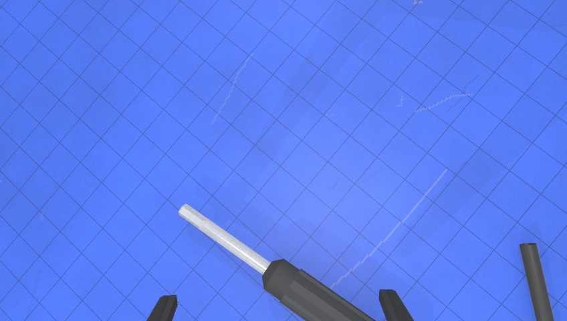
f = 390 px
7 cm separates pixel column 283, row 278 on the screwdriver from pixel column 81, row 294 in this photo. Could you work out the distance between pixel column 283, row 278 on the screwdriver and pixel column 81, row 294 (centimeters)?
7
